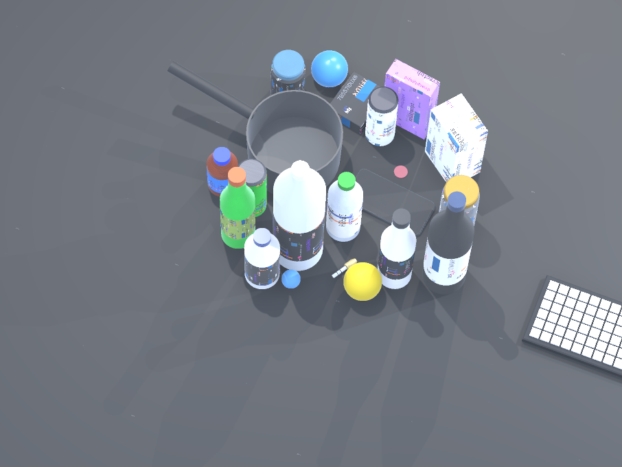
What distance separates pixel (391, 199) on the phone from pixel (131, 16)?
0.6 m
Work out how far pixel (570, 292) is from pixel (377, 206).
0.37 m
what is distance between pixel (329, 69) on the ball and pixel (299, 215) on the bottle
0.41 m
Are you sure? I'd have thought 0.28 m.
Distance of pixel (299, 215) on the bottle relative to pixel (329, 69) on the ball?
0.41 m
